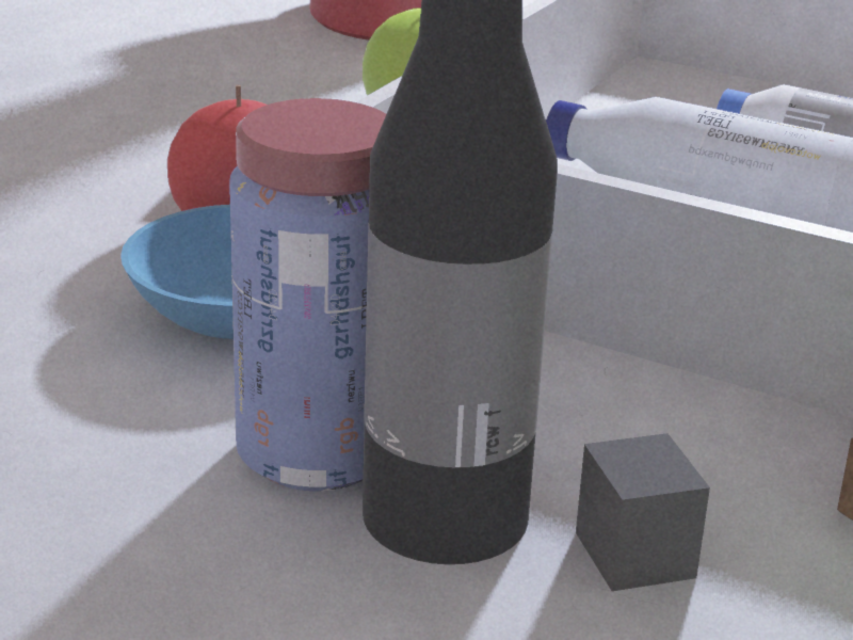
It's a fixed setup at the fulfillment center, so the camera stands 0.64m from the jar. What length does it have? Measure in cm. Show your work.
Distance from the camera ~ 64.0 cm, as given
Edge pixels: (286, 487), (310, 98)
Size in the image = sqrt((310 - 286)**2 + (487 - 98)**2) = 390 px
Focal length ~ 1570 px
Real size = distance from the camera * size in the image / focal length = 64.0 * 390 / 1570 = 15.9 cm
